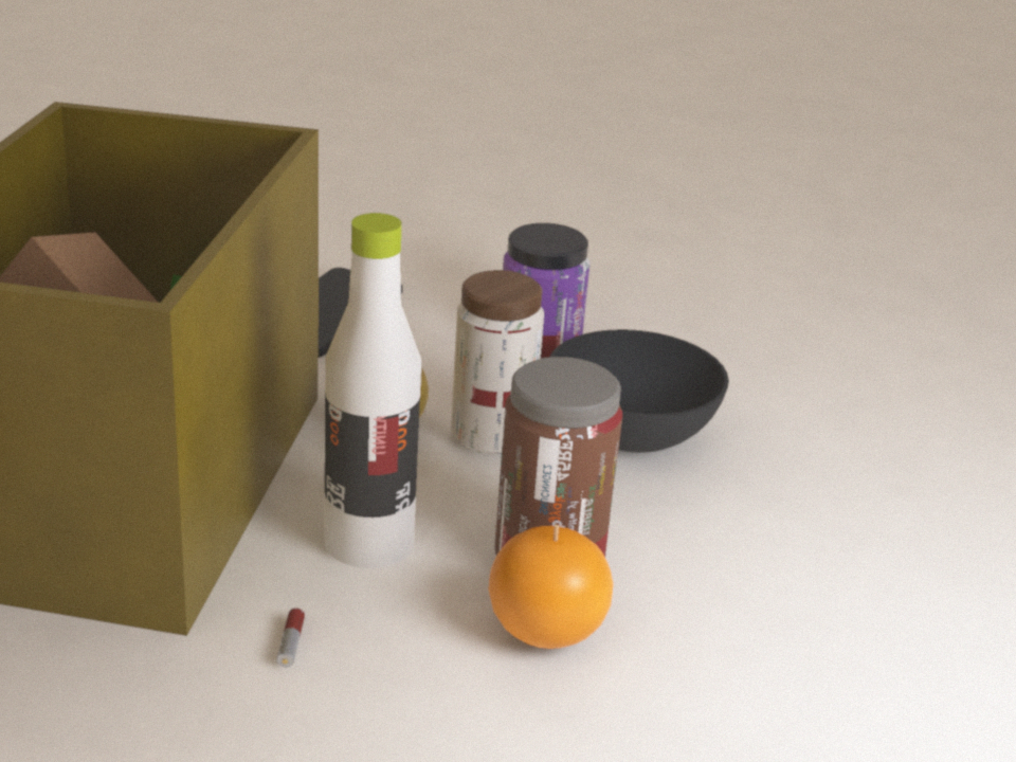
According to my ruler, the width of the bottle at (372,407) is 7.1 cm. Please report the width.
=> 7.1 cm
